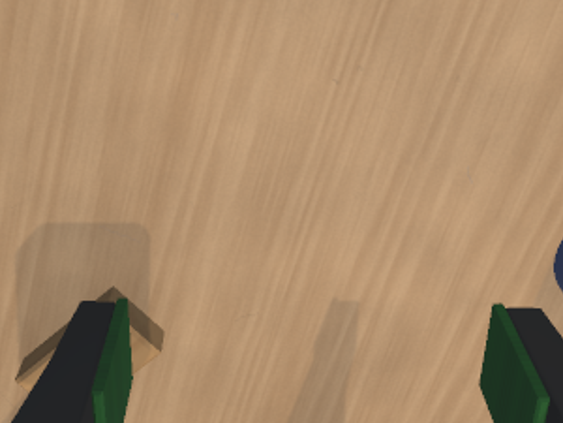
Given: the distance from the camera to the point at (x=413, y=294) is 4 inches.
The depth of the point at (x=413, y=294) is 4 inches.
